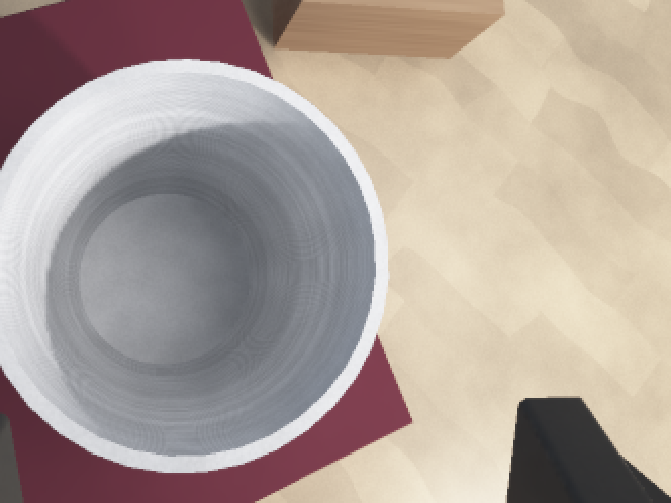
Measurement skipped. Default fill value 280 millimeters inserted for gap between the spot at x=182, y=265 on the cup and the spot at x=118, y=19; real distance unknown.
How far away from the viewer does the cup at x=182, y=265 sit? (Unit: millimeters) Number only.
220
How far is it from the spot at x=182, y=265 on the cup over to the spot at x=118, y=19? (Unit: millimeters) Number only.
86
